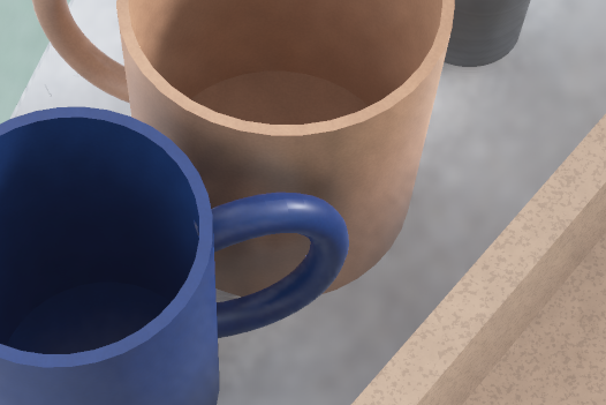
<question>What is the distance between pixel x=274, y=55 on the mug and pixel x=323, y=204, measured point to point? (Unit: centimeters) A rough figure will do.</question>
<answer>11cm</answer>
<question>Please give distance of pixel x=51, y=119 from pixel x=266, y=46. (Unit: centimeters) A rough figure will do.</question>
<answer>12cm</answer>
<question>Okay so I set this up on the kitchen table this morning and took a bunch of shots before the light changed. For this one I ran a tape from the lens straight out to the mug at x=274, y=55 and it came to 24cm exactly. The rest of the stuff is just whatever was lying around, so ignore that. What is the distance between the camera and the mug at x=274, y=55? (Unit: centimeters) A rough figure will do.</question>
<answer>24cm</answer>
